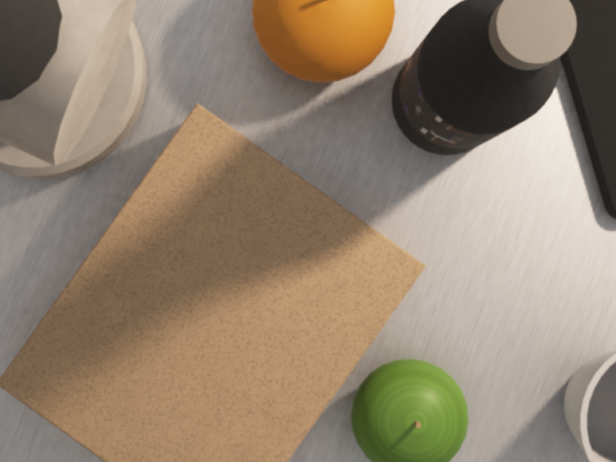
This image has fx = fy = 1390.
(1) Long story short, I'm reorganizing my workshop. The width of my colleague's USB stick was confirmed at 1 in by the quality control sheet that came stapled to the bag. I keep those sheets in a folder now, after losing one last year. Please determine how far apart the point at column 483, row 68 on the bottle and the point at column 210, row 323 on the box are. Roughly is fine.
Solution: 8 in
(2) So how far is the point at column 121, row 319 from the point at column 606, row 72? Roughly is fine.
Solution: 11 in
